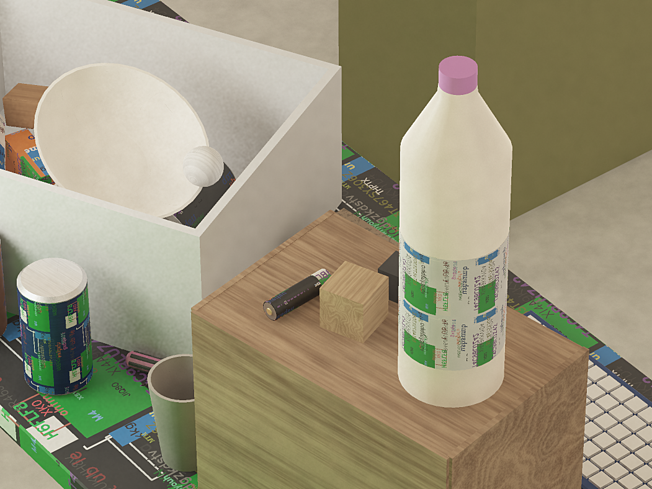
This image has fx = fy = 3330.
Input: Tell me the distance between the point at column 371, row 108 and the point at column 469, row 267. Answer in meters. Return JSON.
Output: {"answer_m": 2.26}
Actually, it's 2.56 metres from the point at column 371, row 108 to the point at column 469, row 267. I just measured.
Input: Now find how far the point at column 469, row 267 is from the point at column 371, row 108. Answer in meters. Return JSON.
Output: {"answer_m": 2.56}
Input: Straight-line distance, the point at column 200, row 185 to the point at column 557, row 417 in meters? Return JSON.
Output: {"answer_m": 0.65}
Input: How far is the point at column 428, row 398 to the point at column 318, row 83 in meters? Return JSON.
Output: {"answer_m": 0.71}
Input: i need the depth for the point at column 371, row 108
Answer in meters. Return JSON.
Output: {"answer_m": 5.53}
